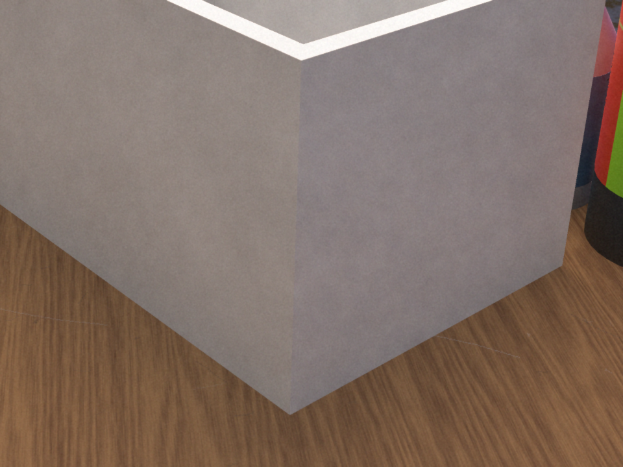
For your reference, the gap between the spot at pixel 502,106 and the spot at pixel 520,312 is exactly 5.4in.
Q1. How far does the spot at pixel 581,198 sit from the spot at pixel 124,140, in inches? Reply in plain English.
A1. Straight line: 13.3in.

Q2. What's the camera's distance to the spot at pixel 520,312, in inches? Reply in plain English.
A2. That's 28.4in.

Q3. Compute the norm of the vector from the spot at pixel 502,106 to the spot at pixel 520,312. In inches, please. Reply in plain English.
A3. I get 5.4in.

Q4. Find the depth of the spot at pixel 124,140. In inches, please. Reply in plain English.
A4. 26.2in from the camera.

